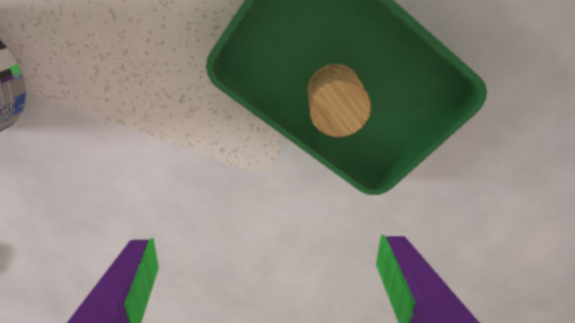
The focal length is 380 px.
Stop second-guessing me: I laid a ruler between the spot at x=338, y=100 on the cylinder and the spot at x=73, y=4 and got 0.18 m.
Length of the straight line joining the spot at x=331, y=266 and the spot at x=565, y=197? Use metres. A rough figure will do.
0.18 m

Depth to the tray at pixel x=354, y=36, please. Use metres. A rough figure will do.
0.24 m

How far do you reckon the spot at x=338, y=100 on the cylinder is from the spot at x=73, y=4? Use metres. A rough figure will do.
0.18 m

